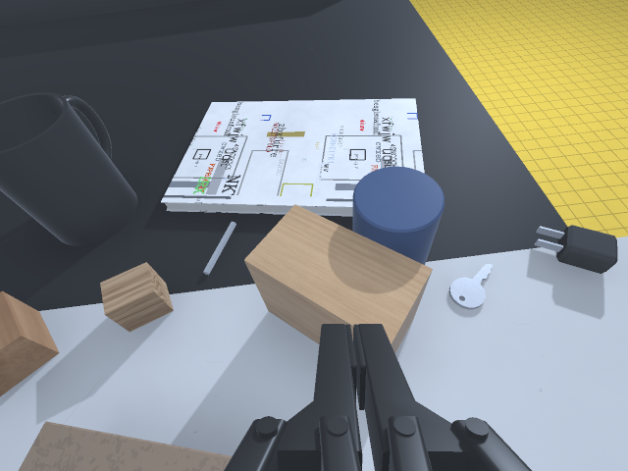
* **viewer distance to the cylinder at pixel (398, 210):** 18 cm
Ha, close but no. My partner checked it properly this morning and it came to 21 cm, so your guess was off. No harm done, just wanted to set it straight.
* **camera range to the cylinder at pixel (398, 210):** 21 cm
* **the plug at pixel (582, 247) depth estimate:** 27 cm
